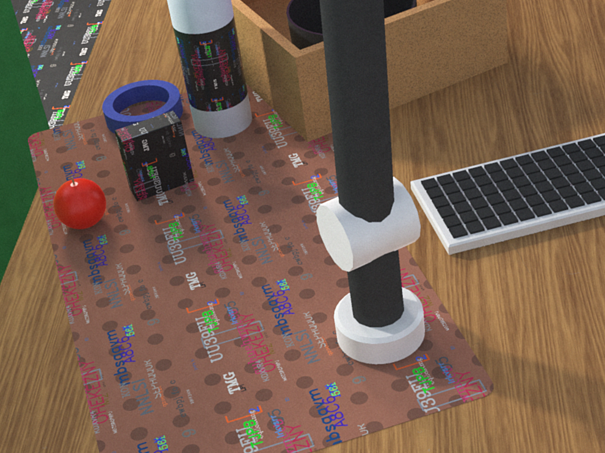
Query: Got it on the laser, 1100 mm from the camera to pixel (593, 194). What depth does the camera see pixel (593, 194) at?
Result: 1100 mm from the camera.
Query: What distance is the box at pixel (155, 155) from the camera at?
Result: That's 1187 mm.
